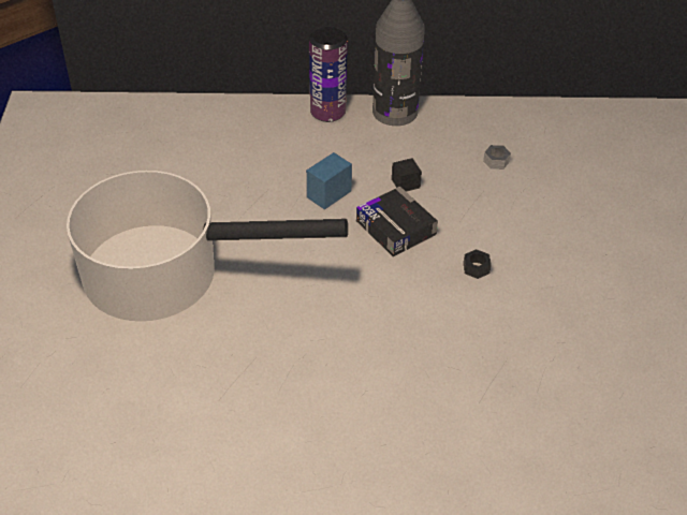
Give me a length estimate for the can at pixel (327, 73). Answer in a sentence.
The longest visible dimension of the can at pixel (327, 73) is 0.5 ft.
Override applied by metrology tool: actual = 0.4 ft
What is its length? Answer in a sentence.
The longest visible dimension of the can at pixel (327, 73) is 0.4 ft.
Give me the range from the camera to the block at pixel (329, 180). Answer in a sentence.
The block at pixel (329, 180) has a depth from the camera of 3.9 ft.
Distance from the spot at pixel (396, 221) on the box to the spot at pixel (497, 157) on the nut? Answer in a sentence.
The distance from the spot at pixel (497, 157) on the nut to the spot at pixel (396, 221) on the box is 0.6 ft.
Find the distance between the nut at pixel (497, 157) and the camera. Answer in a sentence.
Relative to the camera, the nut at pixel (497, 157) sits at a depth of 4.2 ft.
